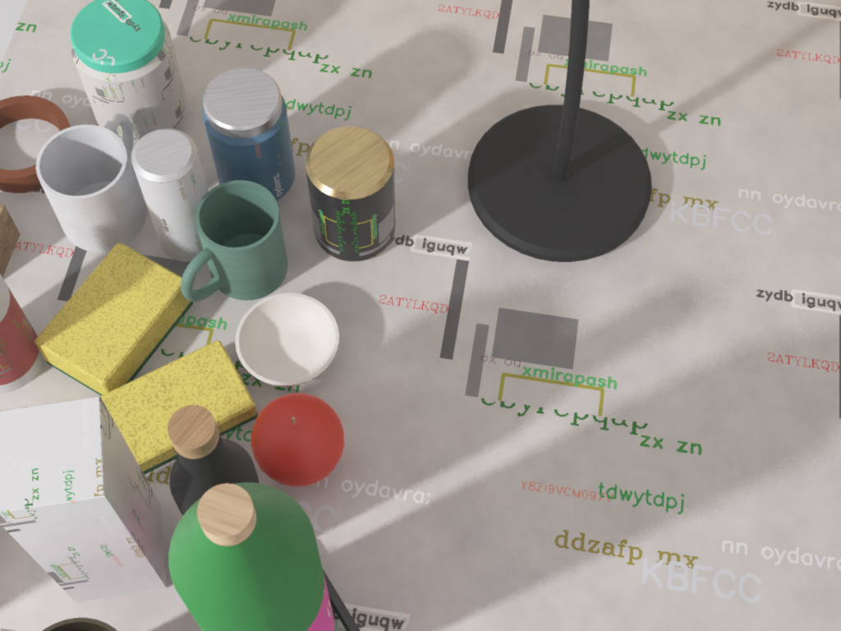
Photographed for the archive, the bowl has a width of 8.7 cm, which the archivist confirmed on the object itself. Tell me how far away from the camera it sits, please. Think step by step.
Actual span ≈ 8.7 cm, as given
Edges: (236, 339), (338, 339)
Apparent span = 338 - 236 = 102 px
Focal length ≈ 1200 px
Distance = focal length × actual span / apparent span = 1200 × 8.7 / 102 = 102.4 cm
